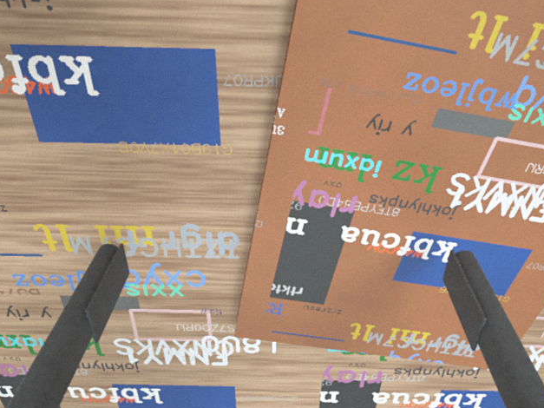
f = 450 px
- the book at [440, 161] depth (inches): 5.8
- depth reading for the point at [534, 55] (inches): 5
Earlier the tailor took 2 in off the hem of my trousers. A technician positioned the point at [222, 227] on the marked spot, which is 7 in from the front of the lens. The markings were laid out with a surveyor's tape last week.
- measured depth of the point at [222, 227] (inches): 7
